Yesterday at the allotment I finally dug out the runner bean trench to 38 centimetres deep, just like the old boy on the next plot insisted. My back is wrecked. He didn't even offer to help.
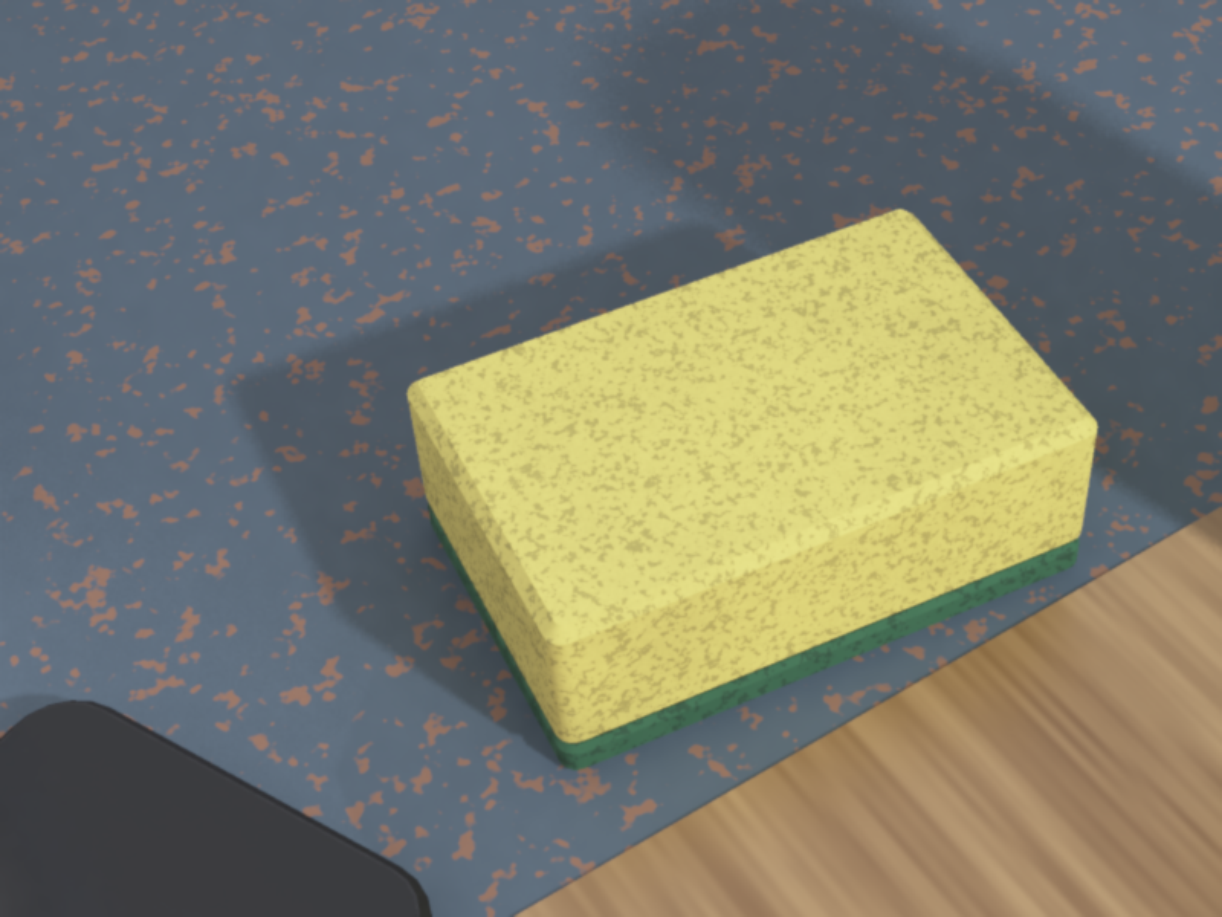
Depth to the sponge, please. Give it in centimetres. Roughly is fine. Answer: Roughly 32 centimetres
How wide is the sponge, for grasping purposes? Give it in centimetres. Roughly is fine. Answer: Roughly 7 centimetres
